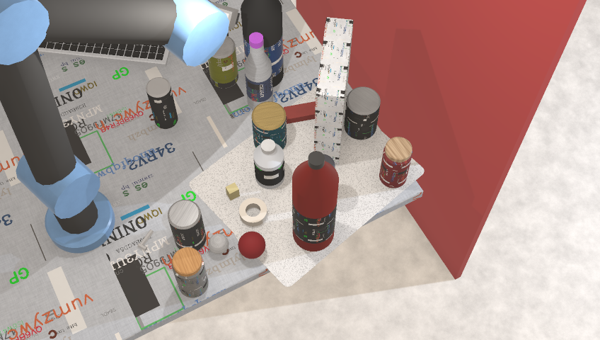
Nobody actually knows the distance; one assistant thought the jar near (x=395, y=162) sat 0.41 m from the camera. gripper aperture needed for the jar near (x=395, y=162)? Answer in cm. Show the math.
Depth ≈ 170.6 cm
Edge pixels: (382, 159), (409, 165)
Size in the image = sqrt((409 - 382)^2 + (165 - 159)^2) = 28 px
Focal length ≈ 820 px
Physical size = depth * size in the image / focal length = 170.6 * 28 / 820 = 5.8 cm
